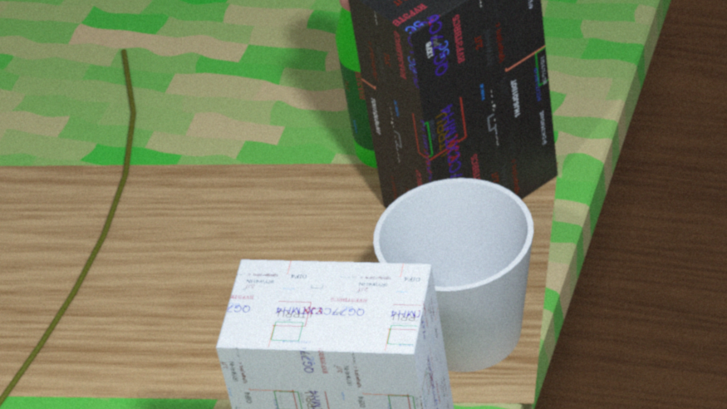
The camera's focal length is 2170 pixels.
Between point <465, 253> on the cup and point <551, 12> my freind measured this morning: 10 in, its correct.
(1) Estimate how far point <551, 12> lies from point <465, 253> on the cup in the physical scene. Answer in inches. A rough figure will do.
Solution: 10 in
